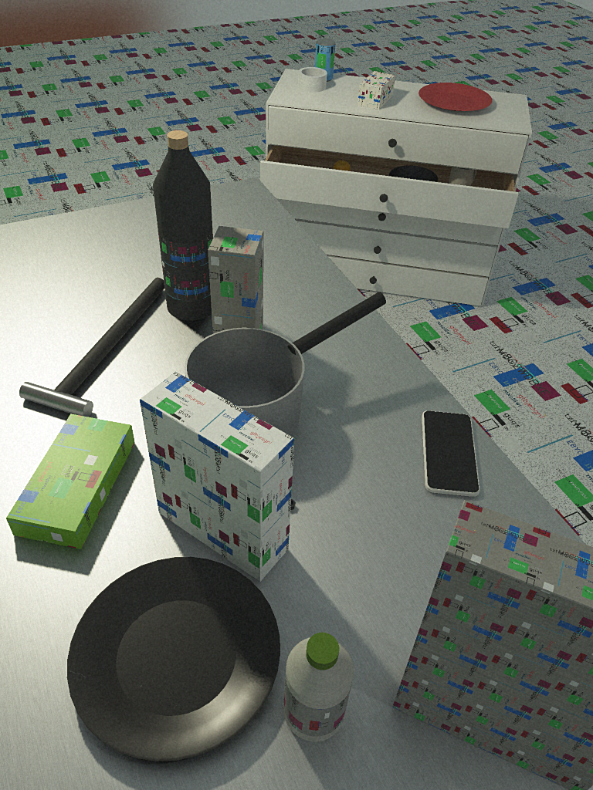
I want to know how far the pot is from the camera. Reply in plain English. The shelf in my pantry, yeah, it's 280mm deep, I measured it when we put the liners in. I'd say 1073mm.
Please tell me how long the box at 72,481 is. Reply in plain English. My estimate is 185mm.
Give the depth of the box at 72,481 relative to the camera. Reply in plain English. 881mm.
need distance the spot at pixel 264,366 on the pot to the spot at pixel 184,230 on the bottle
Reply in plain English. That's roughly 246mm.
